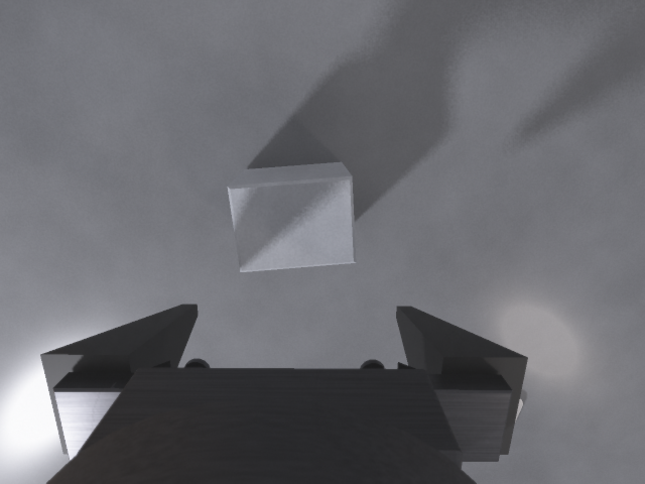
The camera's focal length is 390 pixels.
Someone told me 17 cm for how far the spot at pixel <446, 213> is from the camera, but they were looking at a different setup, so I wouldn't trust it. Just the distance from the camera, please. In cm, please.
16.9 centimetres
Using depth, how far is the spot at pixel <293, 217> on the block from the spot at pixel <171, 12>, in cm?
8.9 centimetres
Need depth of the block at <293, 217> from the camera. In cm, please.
12.6 centimetres
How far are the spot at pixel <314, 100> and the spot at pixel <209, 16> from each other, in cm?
4.8 centimetres
